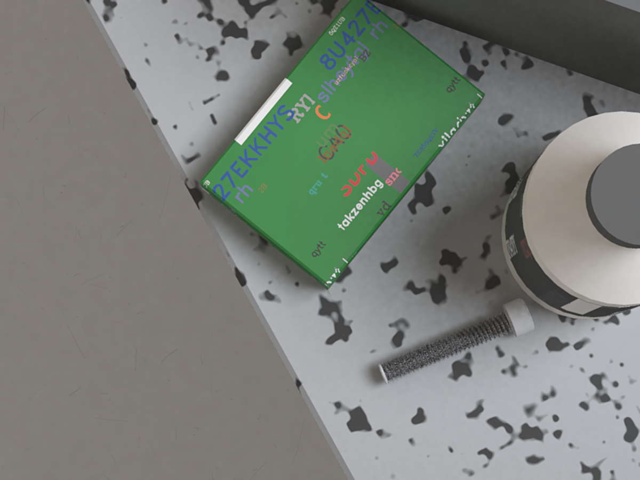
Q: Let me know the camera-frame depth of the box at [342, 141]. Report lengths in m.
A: 0.747 metres.
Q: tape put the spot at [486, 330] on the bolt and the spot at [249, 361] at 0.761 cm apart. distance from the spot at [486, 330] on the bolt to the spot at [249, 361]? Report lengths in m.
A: I think there's been a mix-up: it looks like 0.761 metres, not 0.761 cm.
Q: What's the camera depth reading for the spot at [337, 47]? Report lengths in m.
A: 0.749 metres.
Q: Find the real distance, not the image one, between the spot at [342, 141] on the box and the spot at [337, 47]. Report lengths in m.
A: 0.033 metres.
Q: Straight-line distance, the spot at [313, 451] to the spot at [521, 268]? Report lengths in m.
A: 0.786 metres.
